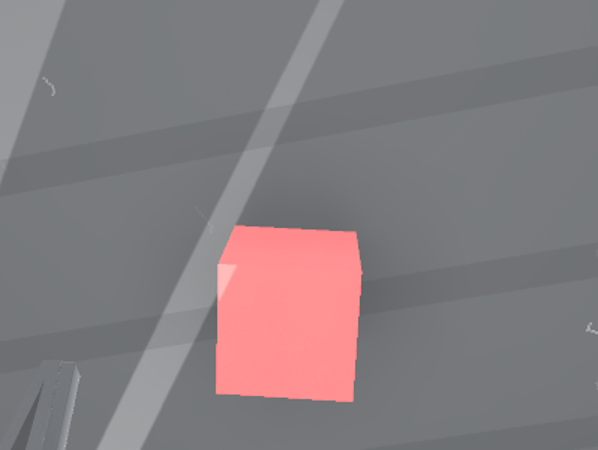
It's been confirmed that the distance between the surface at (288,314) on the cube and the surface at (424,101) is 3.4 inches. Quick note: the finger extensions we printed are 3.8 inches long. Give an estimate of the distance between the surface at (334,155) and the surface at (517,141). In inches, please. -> 2.5
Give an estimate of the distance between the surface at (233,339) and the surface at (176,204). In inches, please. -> 2.3
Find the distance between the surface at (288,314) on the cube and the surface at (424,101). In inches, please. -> 3.4
